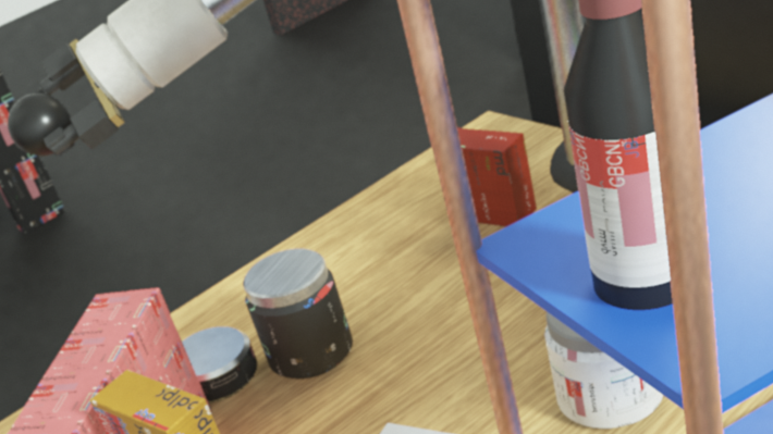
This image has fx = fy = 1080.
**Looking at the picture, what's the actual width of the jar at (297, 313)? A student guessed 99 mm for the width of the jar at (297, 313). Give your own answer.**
84 mm

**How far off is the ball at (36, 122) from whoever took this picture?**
725 mm

